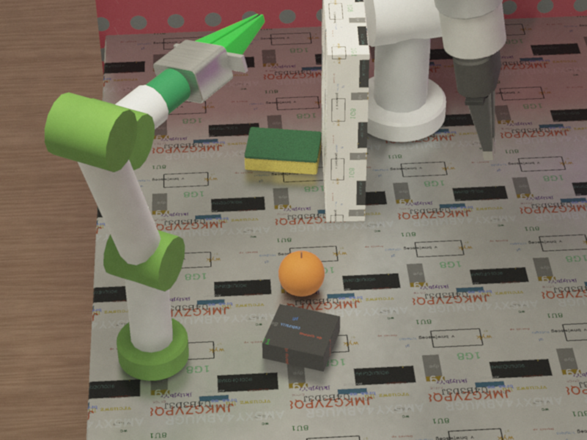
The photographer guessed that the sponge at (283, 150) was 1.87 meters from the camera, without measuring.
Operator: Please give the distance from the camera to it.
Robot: Roughly 2.31 meters.
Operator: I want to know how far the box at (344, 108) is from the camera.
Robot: It's about 2.1 meters away.
